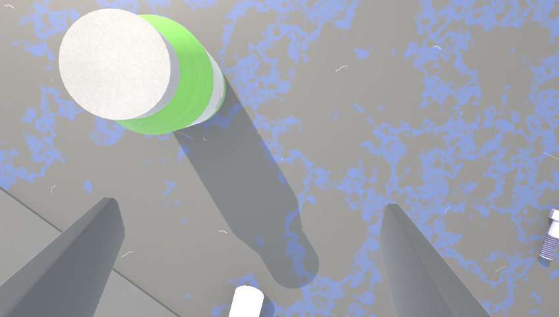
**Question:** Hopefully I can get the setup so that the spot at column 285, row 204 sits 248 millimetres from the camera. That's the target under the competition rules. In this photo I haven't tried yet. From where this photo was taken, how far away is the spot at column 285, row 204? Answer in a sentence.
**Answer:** In camera coordinates, the spot at column 285, row 204 has a depth of 226 millimetres.

